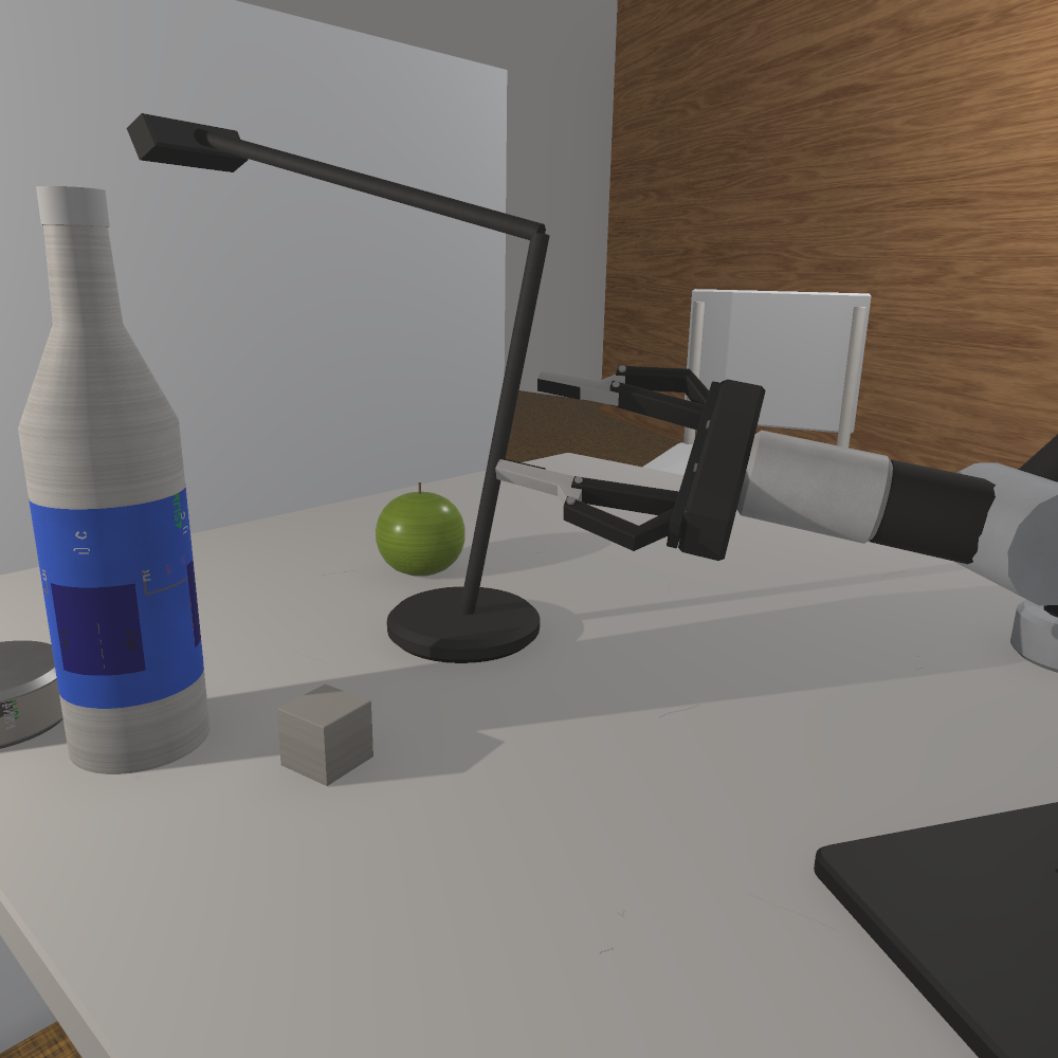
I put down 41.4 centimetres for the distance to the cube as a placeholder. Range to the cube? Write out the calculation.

True size ≈ 4.9 cm
Edge pixels: (279, 737), (371, 731)
Size in the image = √((371 - 279)² + (737 - 731)²) = 92 px
Focal length ≈ 860 px
Distance from the camera = focal length × true size / size in the image = 860 × 4.9 / 92 = 45.8 cm
